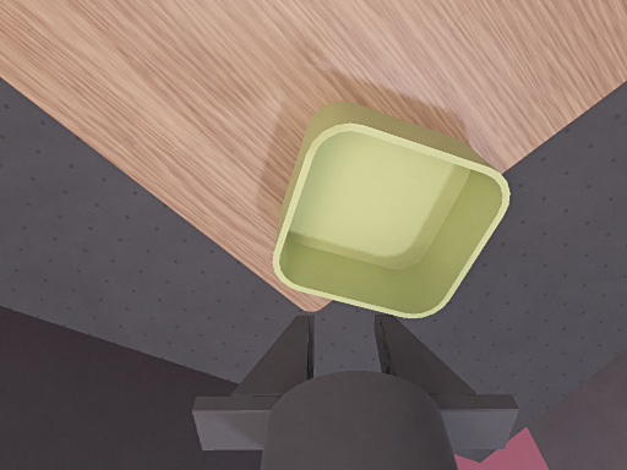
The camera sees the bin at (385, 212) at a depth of 33.9 cm.
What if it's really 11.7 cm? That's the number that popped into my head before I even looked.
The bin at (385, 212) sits 33.9 cm from the camera.
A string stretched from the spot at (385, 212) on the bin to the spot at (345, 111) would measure 10.6 cm.
